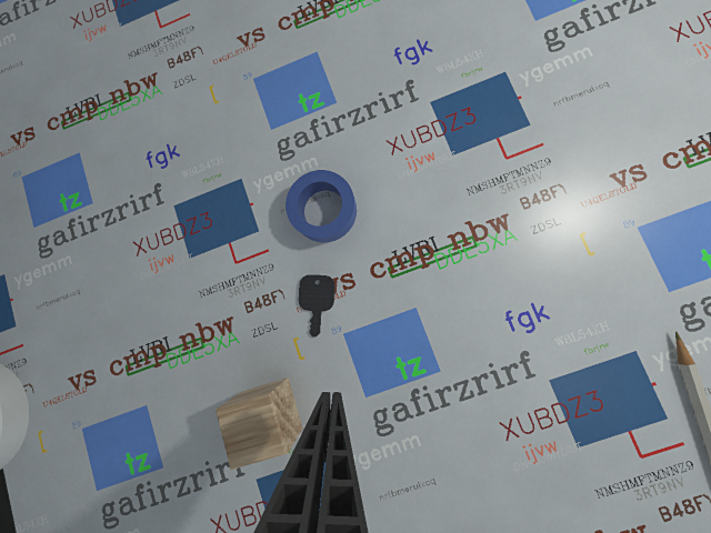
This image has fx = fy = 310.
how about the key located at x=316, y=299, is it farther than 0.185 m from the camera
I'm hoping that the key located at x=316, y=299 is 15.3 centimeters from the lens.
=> yes
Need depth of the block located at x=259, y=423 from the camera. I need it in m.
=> 0.187
